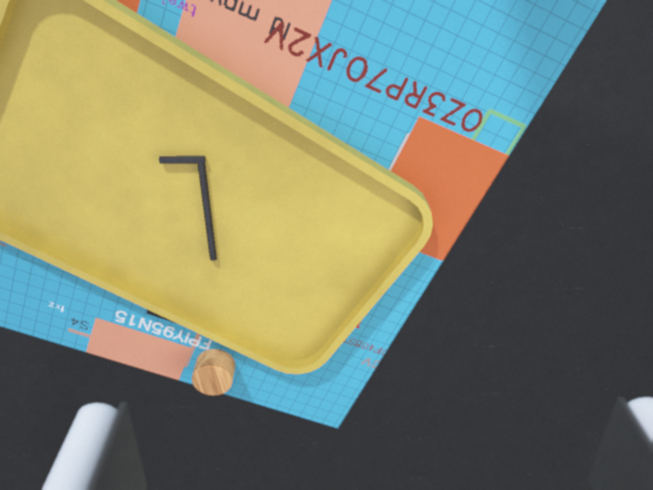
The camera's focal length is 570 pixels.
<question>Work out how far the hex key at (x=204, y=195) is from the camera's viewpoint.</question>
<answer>0.361m</answer>
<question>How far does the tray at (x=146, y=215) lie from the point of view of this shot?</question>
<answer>0.373m</answer>
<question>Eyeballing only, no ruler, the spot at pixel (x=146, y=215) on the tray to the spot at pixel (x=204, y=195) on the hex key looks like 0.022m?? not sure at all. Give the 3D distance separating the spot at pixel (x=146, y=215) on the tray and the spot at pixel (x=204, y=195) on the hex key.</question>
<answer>0.044m</answer>
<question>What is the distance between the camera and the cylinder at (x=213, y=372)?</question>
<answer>0.419m</answer>
